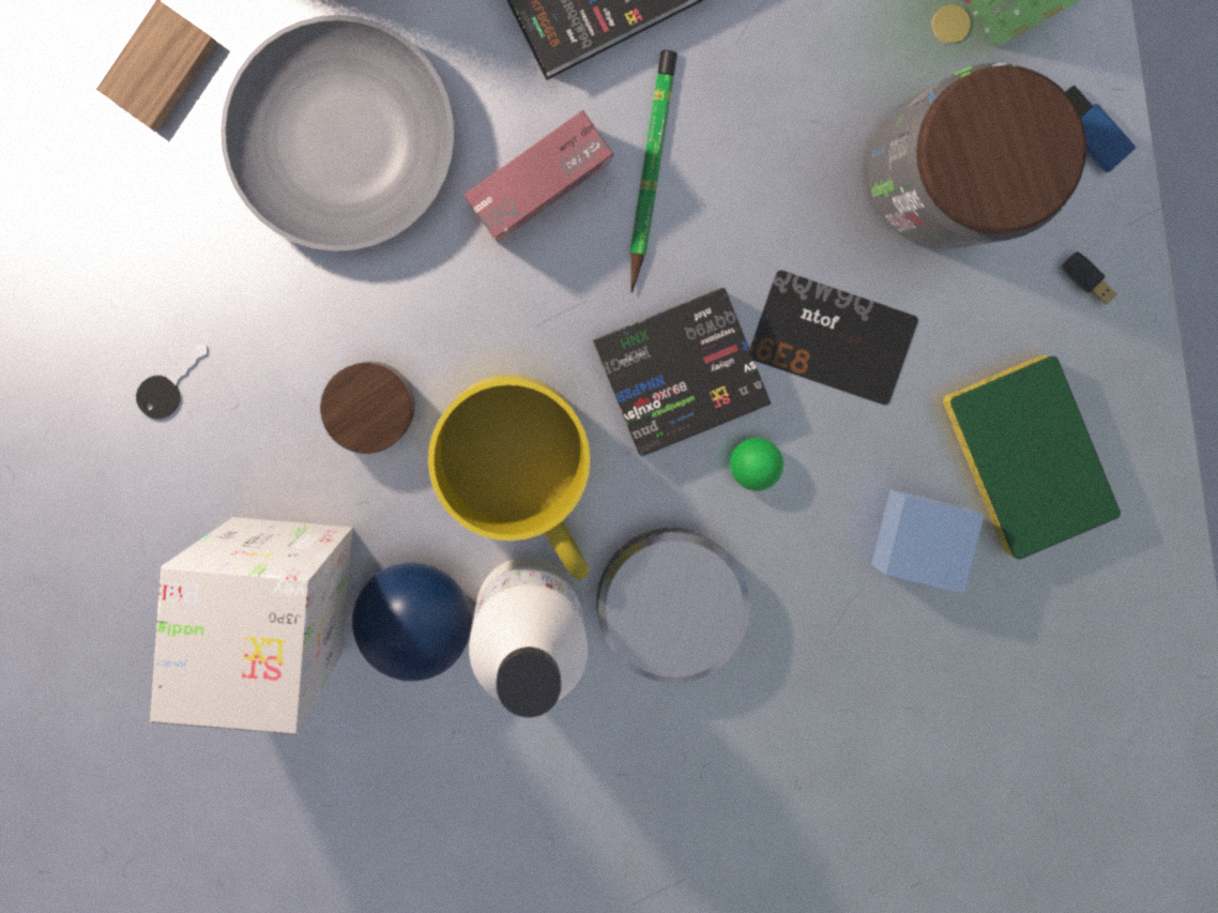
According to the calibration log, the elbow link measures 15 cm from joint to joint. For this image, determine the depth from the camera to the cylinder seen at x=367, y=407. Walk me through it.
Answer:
Physical size: about 5.2 cm
Opposite edges: (320, 407), (414, 407)
Apparent size = 414 - 320 = 94 px
Focal length: about 1930 px
Depth = focal length * physical size / apparent size = 1930 * 5.2 / 94 = 106.8 cm
